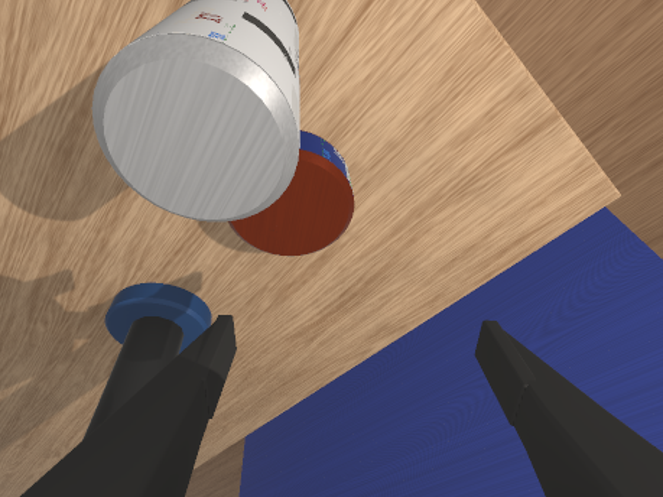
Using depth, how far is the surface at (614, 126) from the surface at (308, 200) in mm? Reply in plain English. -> roughly 1093 mm
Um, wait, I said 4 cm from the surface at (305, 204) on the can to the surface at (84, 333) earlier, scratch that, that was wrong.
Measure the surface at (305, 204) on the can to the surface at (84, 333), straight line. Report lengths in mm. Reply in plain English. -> Straight line: 285 mm.
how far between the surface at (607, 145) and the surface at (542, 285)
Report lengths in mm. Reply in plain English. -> 649 mm
